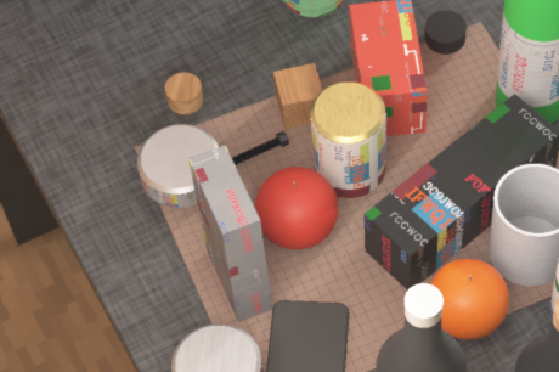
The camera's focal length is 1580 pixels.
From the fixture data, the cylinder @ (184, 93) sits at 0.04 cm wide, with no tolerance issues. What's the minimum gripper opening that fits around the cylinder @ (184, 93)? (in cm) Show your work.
0.04 cm can't be right, so I'll go by the picture.
Distance ≈ 167.0 cm
Edges: (167, 93), (202, 93)
Size in the image = 202 - 167 = 35 px
True size = distance * size in the image / focal length = 167.0 * 35 / 1580 = 3.7 cm
